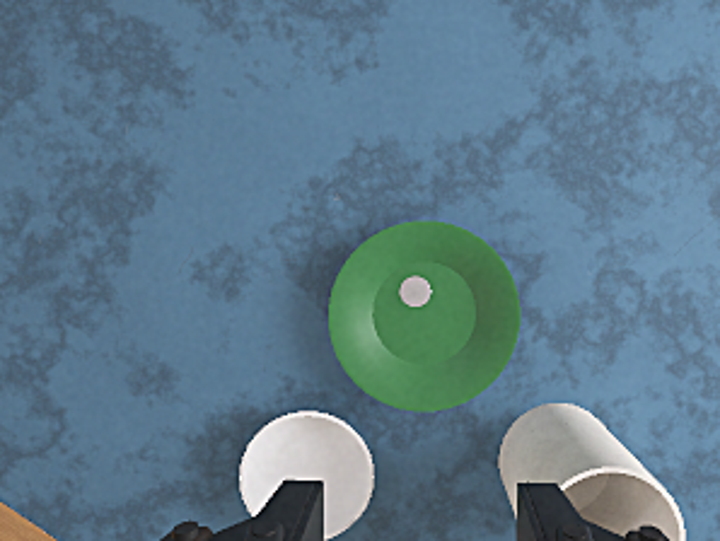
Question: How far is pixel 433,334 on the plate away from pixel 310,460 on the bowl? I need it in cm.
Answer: 13.3 cm.

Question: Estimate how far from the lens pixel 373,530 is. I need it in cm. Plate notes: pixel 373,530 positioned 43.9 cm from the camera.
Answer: 43.9 cm.

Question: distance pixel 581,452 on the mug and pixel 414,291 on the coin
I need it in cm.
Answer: 15.7 cm.

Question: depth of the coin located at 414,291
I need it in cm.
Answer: 41.4 cm.

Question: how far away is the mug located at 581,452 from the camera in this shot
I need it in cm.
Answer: 33 cm.

